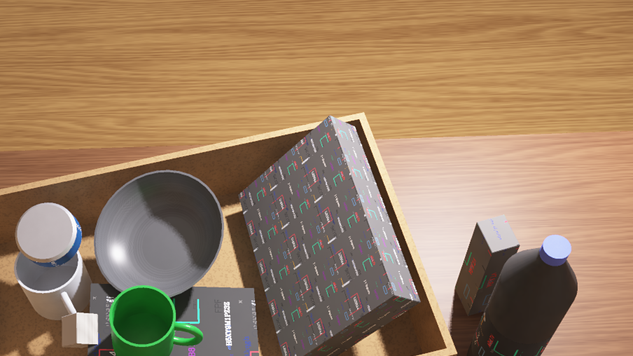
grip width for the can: 9 cm
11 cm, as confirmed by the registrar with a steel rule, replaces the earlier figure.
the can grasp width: 11 cm
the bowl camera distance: 148.5 cm
